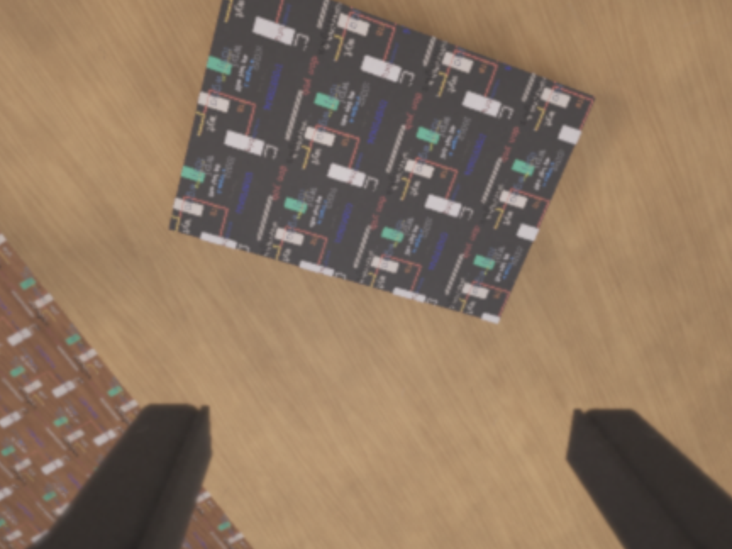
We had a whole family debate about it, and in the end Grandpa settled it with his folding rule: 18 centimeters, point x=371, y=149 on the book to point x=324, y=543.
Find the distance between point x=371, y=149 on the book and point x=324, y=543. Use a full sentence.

In the real scene, point x=371, y=149 on the book and point x=324, y=543 are separated by 18 centimeters, point to point.

